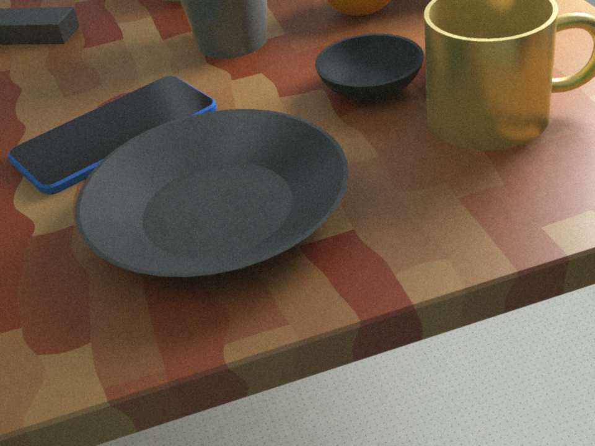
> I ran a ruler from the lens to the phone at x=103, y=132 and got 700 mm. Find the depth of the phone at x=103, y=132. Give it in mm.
700 mm.
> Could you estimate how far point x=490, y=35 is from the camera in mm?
667 mm.
